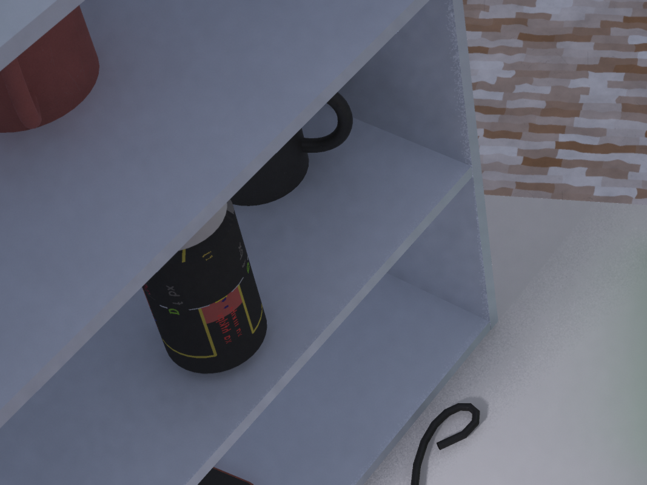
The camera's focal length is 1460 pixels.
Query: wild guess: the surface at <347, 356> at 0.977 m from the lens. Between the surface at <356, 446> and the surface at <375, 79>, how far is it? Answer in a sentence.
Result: The surface at <375, 79> and the surface at <356, 446> are 0.259 m apart.
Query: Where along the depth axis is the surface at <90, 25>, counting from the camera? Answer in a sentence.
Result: The surface at <90, 25> sits 0.859 m from the camera.
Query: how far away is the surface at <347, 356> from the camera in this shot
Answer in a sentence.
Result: The surface at <347, 356> sits 1.079 m from the camera.
